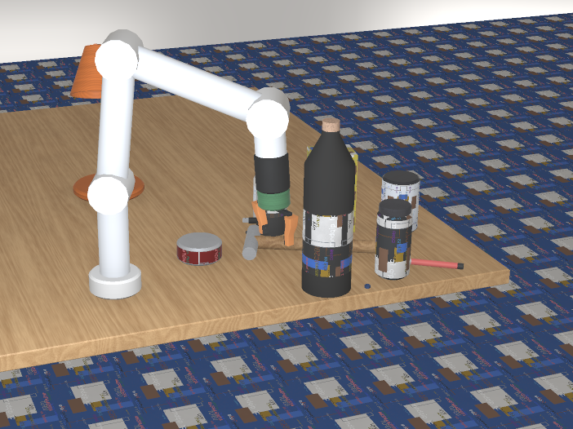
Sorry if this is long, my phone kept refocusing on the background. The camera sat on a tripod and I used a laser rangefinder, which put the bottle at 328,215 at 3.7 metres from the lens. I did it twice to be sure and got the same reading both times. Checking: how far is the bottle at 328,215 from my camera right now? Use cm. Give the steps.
Depth = 370.0 cm (as stated)
No estimate is needed, so the answer is 370.0 cm.
